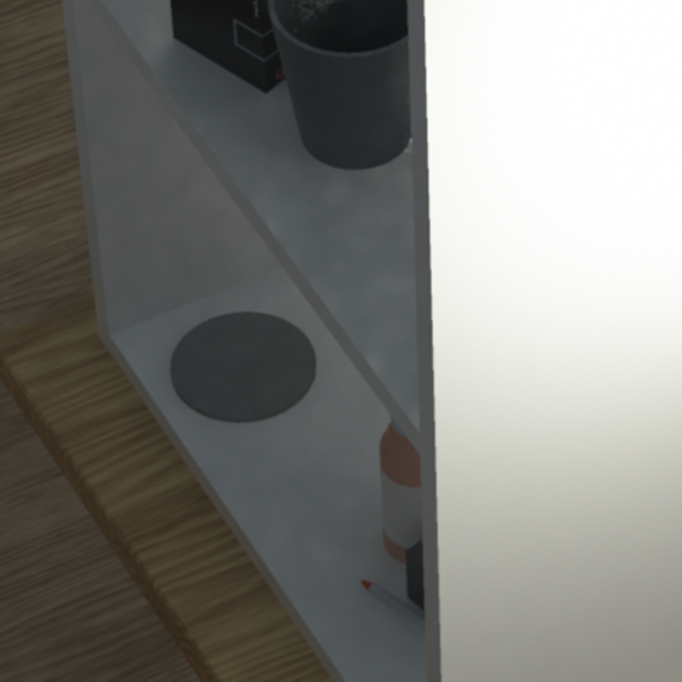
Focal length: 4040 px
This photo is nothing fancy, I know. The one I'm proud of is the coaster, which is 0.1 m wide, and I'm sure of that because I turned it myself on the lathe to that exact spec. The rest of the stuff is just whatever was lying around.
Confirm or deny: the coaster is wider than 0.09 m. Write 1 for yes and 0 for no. 1
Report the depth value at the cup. 2.37 m
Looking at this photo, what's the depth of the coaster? 2.81 m
